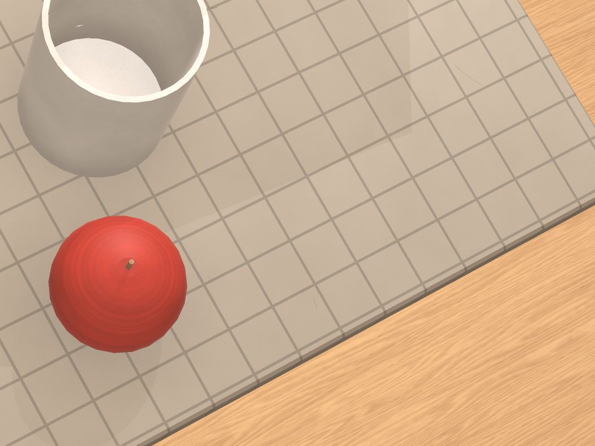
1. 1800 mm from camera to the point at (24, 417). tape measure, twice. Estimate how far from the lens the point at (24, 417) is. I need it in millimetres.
1800 mm
